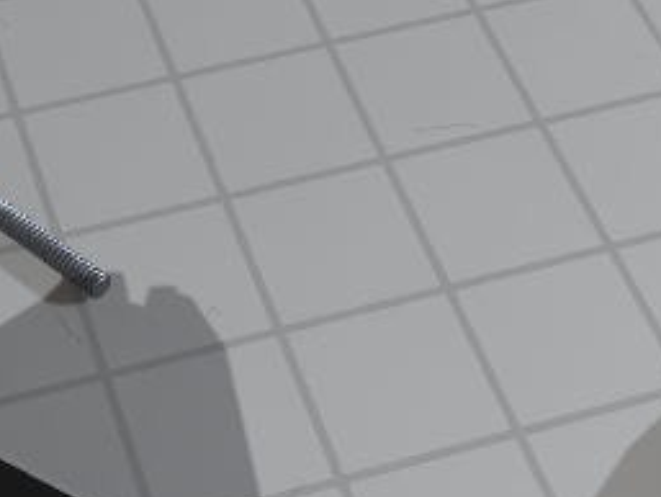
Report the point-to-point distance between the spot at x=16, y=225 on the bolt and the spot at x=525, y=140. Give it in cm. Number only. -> 9.7
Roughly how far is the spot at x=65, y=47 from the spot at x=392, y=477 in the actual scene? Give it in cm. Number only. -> 11.3
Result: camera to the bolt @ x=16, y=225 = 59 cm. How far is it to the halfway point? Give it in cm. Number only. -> 29.5
